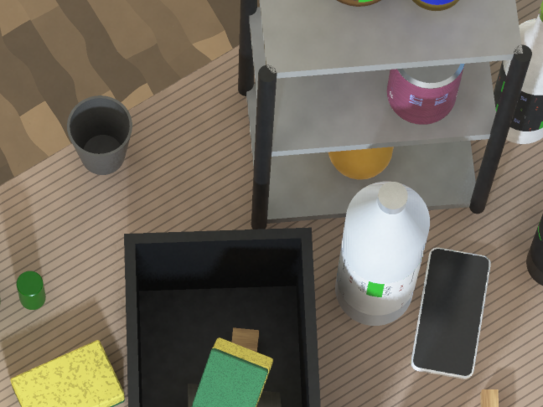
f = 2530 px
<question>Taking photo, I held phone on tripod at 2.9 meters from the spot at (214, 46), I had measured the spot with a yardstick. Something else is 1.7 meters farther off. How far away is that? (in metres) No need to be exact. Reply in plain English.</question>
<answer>It works out to 4.6 meters.</answer>
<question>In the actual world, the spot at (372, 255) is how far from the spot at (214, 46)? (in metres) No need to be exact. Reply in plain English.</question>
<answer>A straight line from the spot at (372, 255) to the spot at (214, 46) would be 1 meter long.</answer>
